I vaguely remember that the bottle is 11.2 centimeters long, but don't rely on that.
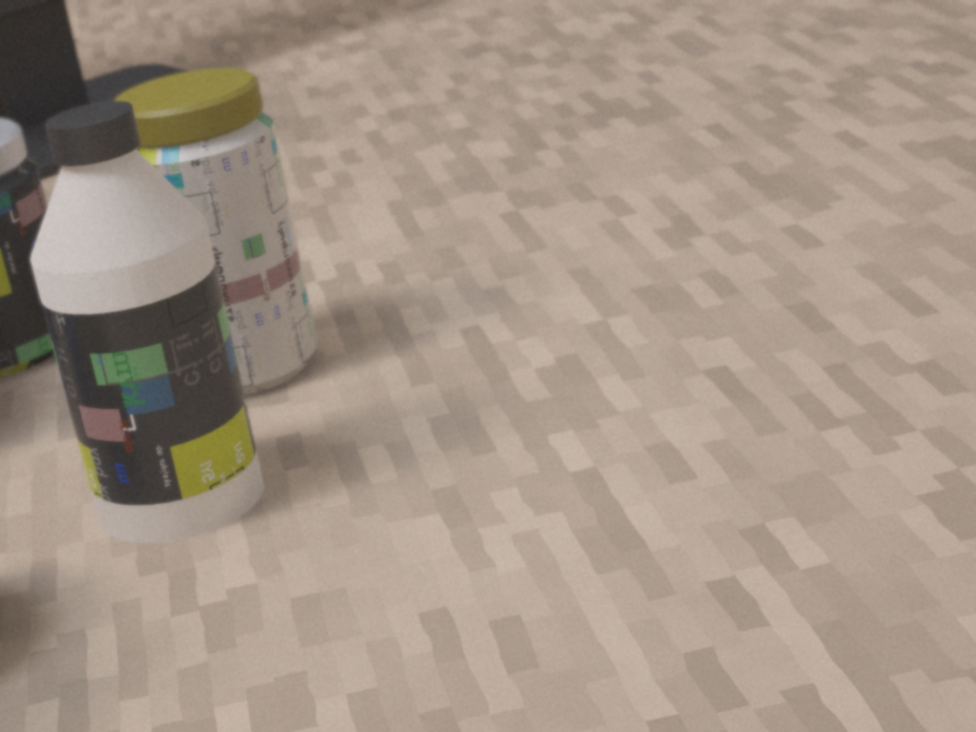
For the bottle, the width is 6.1 centimeters.
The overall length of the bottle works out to 15.4 centimeters.
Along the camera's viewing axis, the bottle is 63.9 centimeters out.
